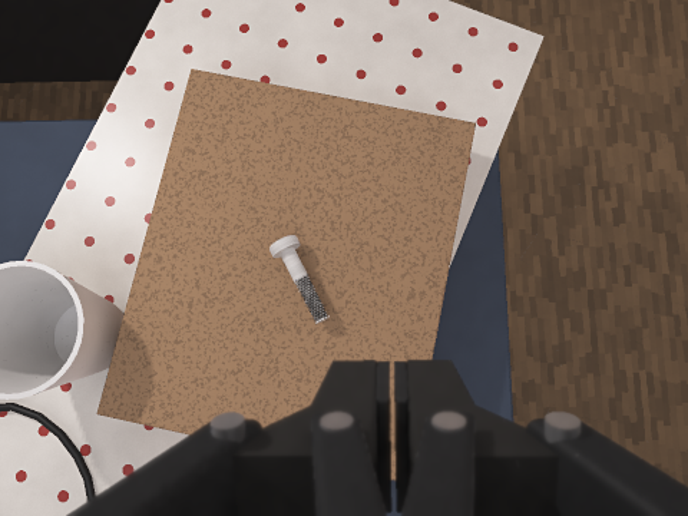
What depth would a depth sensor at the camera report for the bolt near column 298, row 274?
0.365 meters
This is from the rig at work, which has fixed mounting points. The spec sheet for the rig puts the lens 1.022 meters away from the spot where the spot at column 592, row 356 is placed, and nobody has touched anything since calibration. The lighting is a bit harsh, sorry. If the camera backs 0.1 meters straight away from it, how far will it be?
1.122 meters
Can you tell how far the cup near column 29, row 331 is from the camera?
0.402 meters
